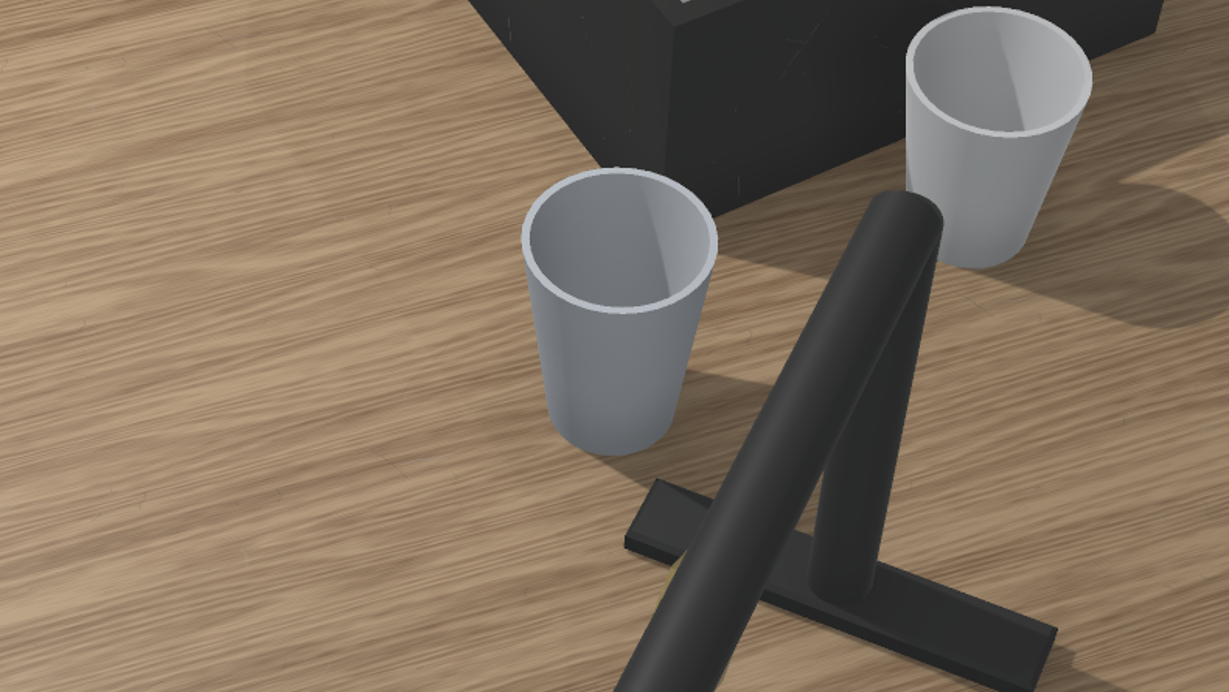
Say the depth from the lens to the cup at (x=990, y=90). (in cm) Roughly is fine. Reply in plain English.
Its depth is about 104 centimetres.
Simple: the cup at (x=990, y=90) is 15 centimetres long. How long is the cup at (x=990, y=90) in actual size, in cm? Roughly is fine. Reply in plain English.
It's 15 centimetres.
